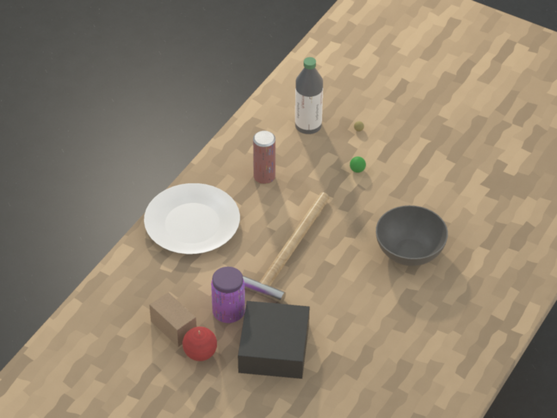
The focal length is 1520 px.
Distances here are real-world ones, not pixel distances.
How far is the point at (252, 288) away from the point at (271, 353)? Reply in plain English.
~0.2 m
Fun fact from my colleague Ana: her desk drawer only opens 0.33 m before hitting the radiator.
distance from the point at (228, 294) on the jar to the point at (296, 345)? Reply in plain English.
Around 0.2 m, point to point.
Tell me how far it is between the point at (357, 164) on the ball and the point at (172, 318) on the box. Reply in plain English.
It comes to 0.6 m.
